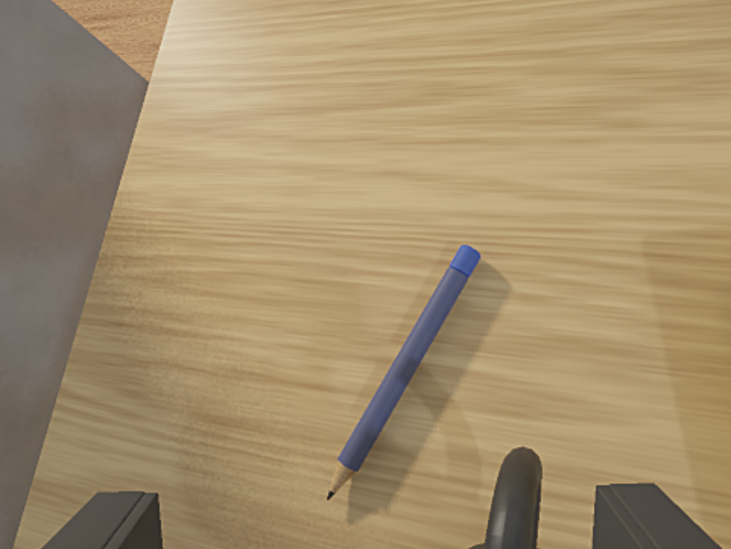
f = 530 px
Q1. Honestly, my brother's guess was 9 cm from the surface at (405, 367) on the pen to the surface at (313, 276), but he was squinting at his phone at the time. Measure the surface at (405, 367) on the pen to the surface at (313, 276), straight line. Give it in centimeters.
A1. 7

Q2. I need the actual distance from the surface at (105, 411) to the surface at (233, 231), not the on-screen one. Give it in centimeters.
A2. 11

